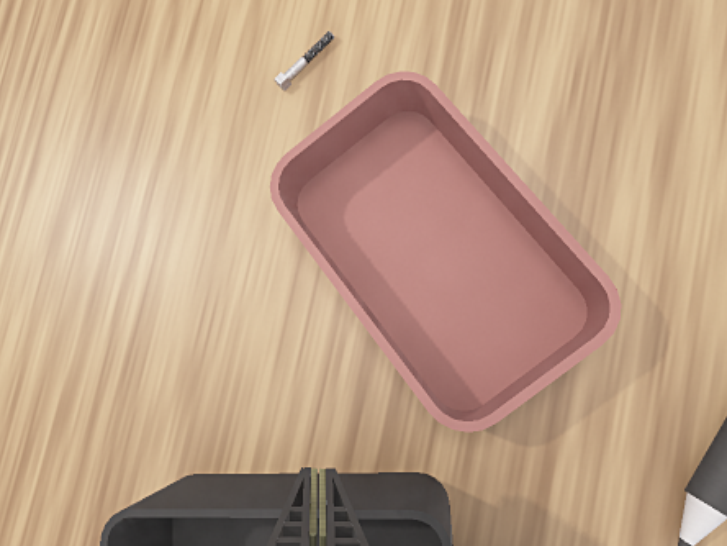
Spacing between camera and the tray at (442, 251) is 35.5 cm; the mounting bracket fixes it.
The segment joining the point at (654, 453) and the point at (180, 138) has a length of 34.6 cm.
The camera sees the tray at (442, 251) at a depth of 35.5 cm.
